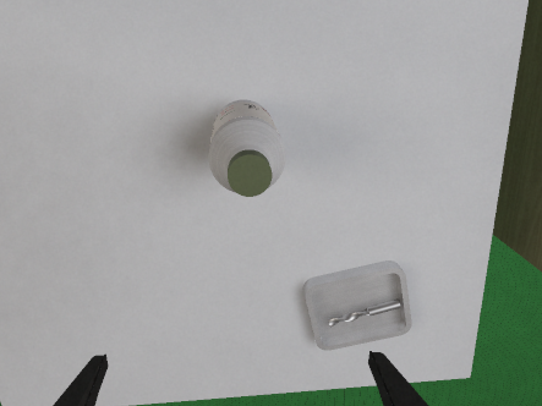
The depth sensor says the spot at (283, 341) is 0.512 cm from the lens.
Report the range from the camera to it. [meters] Roughly 0.512 meters. The 0.512 cm figure must have the wrong number or unit.
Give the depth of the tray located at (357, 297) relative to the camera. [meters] 0.493 meters
